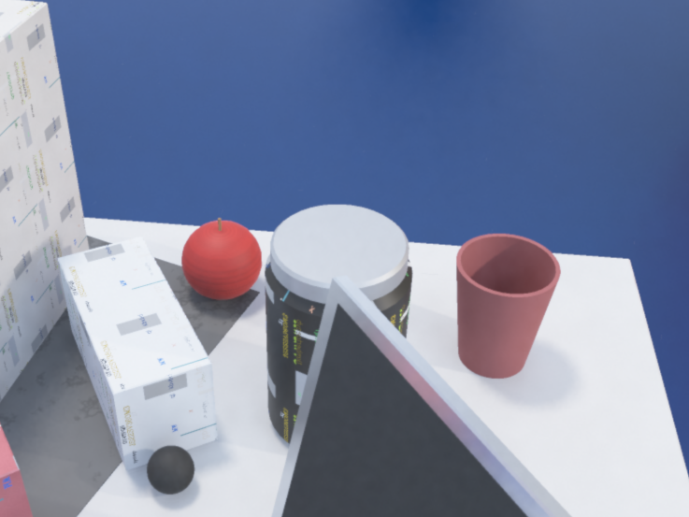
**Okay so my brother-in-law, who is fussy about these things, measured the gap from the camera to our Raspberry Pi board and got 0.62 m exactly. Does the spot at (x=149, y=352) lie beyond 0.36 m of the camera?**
yes

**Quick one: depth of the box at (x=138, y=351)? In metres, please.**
around 0.54 m

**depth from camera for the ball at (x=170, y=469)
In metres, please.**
around 0.53 m

